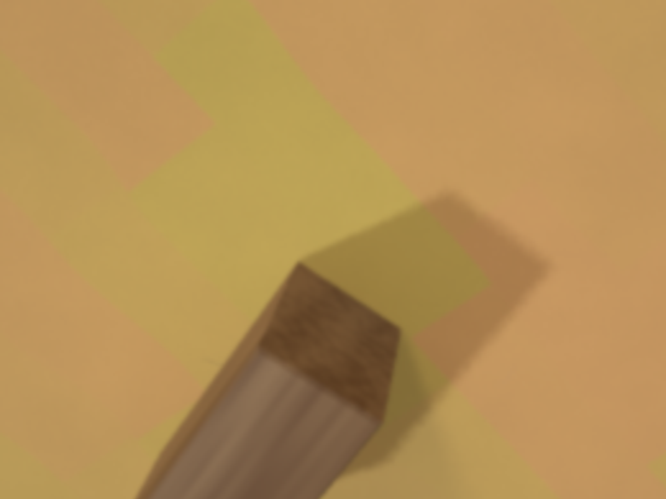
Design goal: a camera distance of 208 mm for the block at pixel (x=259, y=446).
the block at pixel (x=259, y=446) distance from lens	162 mm
